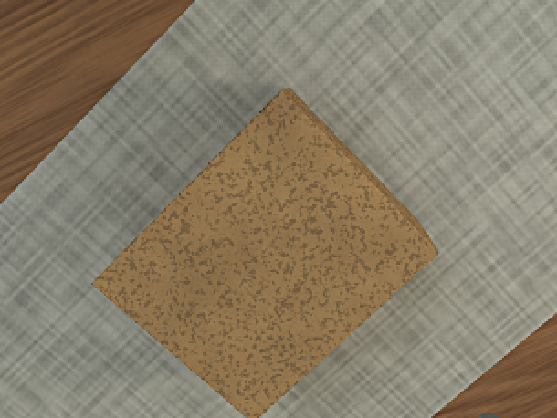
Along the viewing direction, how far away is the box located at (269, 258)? about 41.8 cm
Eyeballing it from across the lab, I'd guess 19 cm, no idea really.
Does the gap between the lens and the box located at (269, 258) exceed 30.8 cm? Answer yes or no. yes
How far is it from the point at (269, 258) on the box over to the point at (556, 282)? about 24.8 cm
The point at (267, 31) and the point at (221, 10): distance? about 3.6 cm
